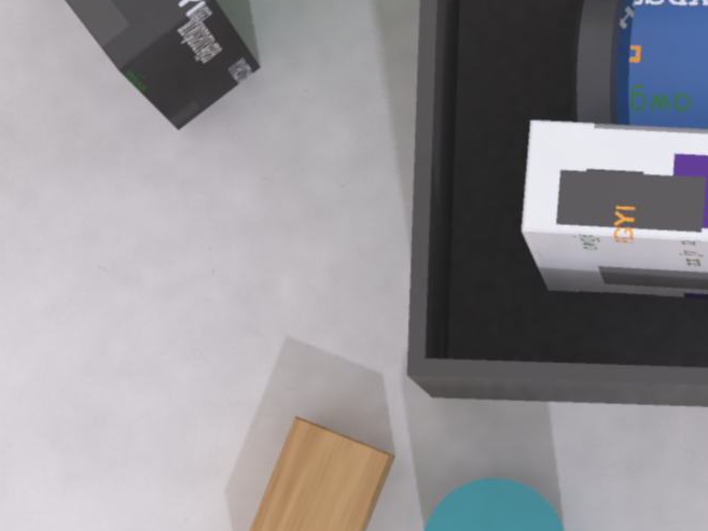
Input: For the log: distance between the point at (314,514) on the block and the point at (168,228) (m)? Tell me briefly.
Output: Close to 0.126 meters.
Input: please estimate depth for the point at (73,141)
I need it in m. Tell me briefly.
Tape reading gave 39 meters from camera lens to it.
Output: 39 meters can't be right. It looks like about 1.332 meters.
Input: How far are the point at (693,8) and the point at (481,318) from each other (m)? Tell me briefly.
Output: Approximately 0.211 meters.
